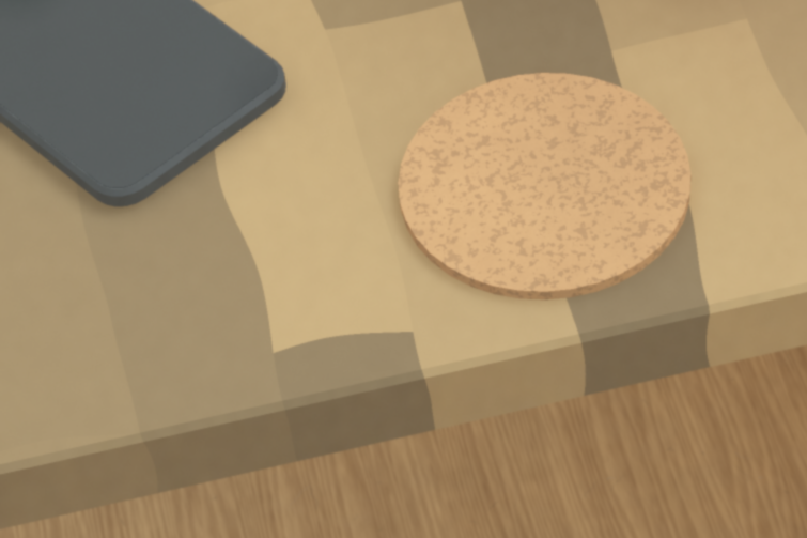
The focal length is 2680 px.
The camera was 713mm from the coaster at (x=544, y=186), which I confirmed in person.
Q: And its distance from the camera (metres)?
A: 0.713
